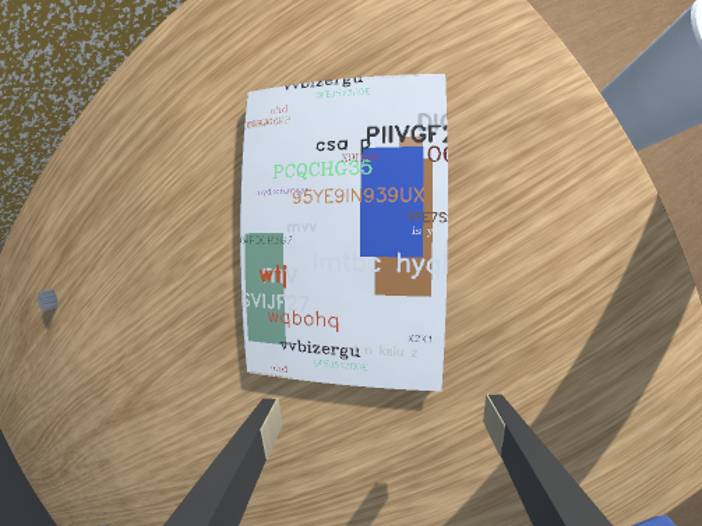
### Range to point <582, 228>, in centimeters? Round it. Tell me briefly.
Maybe 18cm.

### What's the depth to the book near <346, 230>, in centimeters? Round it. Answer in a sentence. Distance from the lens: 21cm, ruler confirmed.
It's 21cm away.

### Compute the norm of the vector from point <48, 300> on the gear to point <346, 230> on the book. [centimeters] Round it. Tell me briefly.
35cm

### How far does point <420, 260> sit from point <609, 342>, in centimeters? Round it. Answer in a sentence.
It comes to 14cm.

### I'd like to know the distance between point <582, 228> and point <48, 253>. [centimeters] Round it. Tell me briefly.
50cm

